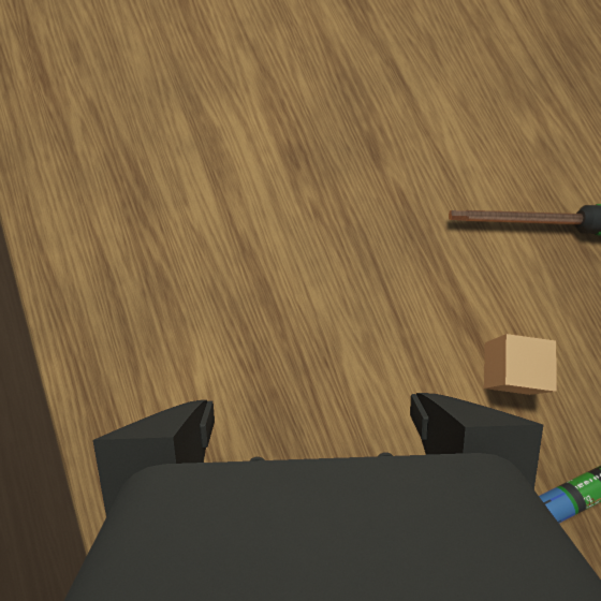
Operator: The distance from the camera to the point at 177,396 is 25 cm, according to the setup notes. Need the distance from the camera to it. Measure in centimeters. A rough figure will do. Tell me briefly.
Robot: Based on your figure, 25 cm.
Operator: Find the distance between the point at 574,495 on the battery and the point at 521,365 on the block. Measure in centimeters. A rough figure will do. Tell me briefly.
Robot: Straight line: 7 cm.
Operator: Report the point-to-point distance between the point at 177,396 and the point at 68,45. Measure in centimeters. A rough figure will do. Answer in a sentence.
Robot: It comes to 24 cm.
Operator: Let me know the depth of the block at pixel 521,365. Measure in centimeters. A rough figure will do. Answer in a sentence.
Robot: The depth is 24 cm.
